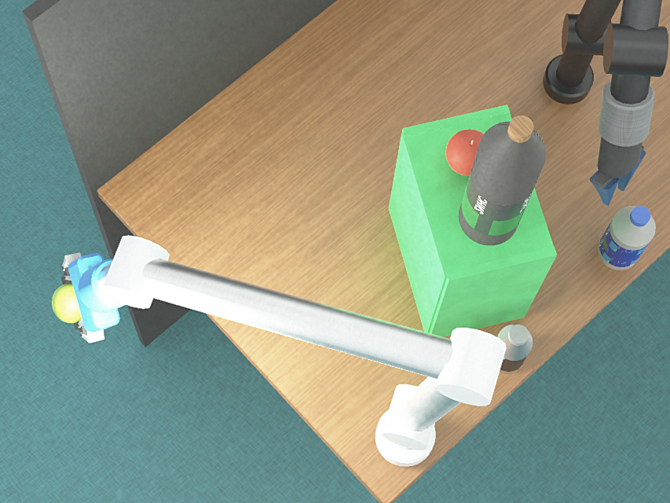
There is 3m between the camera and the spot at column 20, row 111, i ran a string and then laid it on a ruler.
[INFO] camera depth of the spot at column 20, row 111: 3m
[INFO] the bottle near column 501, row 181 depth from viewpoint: 1.6m
